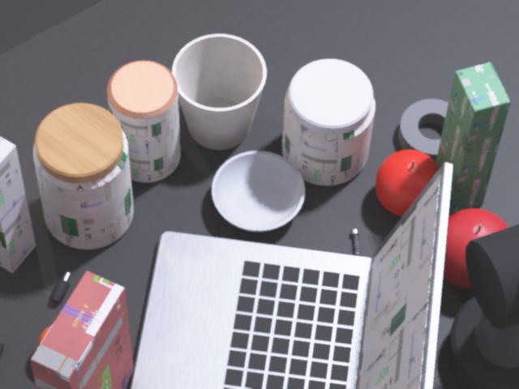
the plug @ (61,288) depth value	1.5 m
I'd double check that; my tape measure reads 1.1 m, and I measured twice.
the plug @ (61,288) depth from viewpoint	1.1 m
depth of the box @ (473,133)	1.1 m
